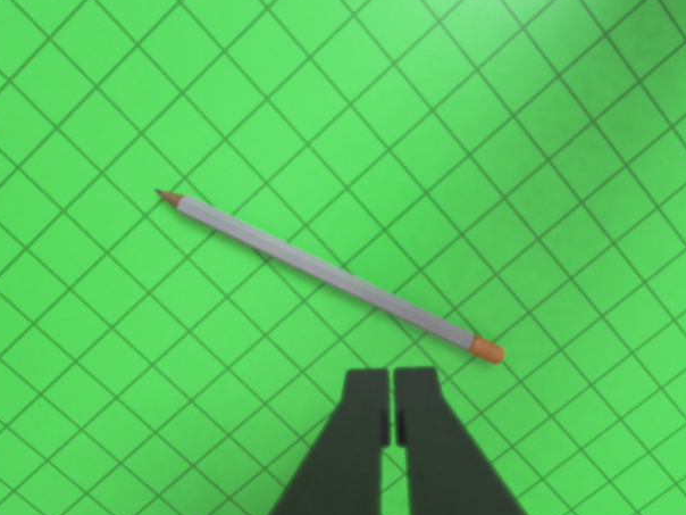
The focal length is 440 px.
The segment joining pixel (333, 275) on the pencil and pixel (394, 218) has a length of 2.9 cm.
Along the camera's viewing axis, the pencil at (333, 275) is 15.5 cm out.
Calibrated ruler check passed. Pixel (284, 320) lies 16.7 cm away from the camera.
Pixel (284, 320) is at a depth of 16.7 cm.
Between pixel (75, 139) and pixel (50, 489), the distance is 13.7 cm.
